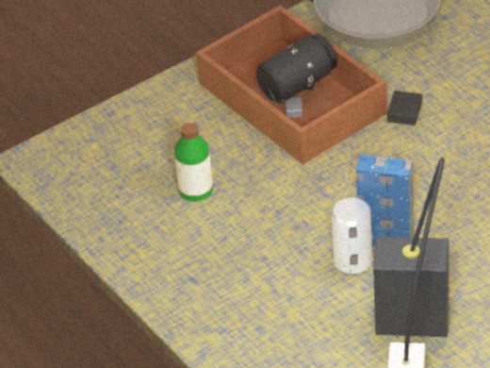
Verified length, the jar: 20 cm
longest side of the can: 18 cm
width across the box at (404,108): 7 cm
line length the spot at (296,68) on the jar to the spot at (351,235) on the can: 55 cm
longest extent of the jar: 20 cm
